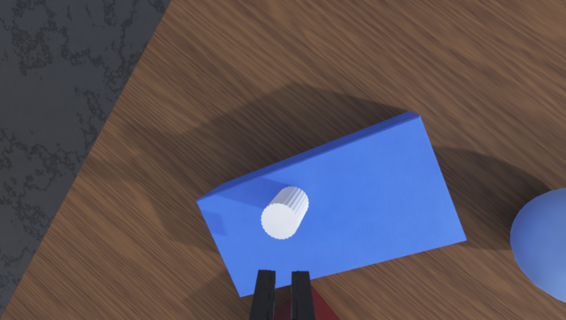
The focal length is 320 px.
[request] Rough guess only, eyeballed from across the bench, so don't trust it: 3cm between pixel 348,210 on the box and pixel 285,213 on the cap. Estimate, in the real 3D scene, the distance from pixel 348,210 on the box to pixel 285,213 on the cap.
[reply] 4cm
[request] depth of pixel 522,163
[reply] 18.1cm
